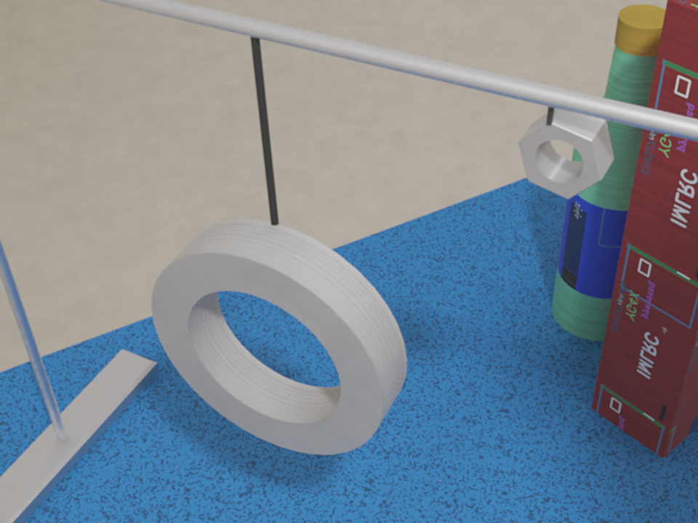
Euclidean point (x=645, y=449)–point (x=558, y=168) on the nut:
34.3cm.
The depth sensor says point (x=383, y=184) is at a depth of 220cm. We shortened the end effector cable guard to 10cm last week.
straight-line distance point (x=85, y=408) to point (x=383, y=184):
161.6cm.
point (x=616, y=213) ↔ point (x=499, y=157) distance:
168.4cm.
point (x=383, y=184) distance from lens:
220cm.
